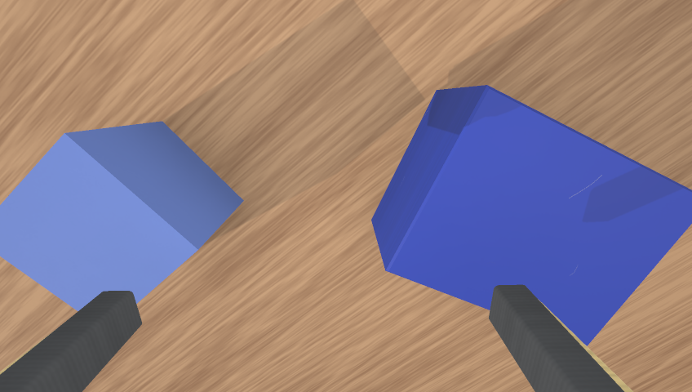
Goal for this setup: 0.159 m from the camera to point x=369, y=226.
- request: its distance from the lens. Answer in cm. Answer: 14.9 cm
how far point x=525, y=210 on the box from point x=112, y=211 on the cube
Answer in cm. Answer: 13.1 cm
